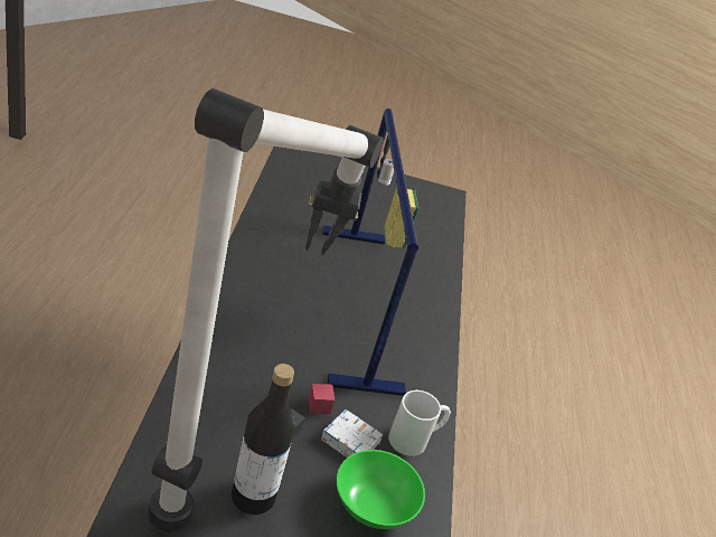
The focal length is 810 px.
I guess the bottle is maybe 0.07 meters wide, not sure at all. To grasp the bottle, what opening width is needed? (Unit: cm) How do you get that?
Depth ≈ 125.3 cm
Endpoints: (244, 433), (290, 444)
Size in the image = sqrt((290 - 244)^2 + (444 - 433)^2) = 47 px
Physical size = depth * size in the image / focal length = 125.3 * 47 / 810 = 7.3 cm
